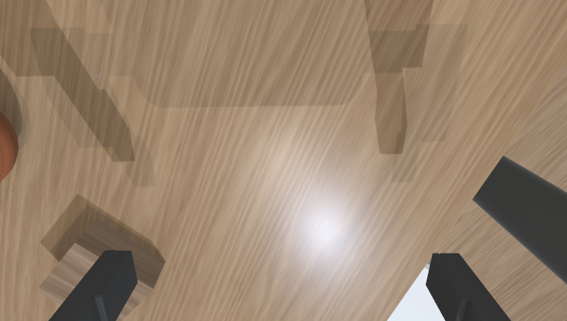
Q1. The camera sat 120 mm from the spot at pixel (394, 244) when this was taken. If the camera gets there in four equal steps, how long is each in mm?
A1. 30 mm

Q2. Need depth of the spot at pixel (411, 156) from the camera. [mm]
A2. 106 mm

